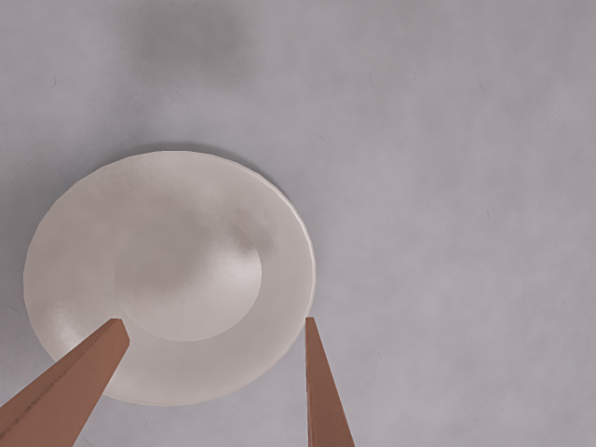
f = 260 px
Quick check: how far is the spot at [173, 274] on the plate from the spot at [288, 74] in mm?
147 millimetres
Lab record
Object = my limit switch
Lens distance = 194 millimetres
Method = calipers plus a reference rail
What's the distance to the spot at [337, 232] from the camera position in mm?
197 millimetres
